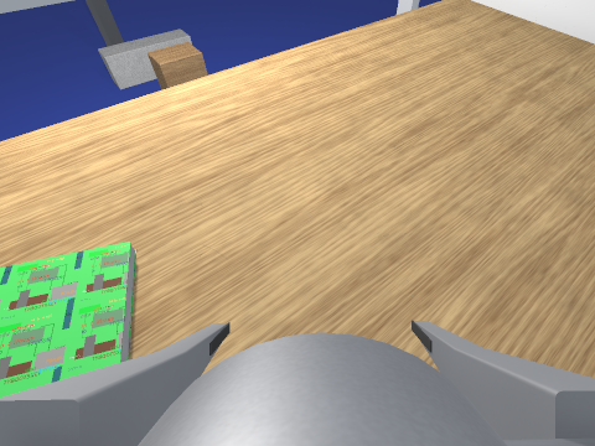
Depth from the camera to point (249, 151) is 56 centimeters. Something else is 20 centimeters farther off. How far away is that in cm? 76 centimeters.
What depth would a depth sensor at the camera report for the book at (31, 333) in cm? 36.1 centimeters.
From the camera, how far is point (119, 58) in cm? 229.1 centimeters.
